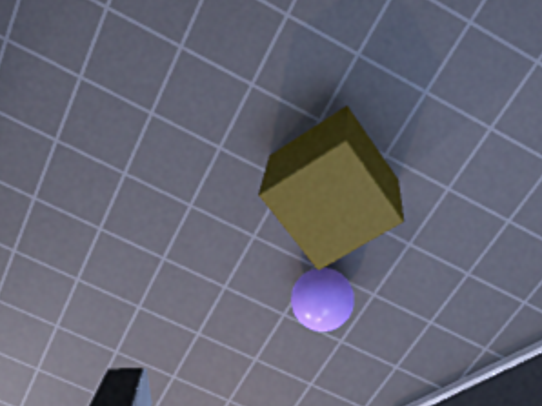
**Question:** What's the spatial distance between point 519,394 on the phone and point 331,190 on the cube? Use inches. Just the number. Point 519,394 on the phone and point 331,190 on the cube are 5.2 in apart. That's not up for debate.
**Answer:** 5.2

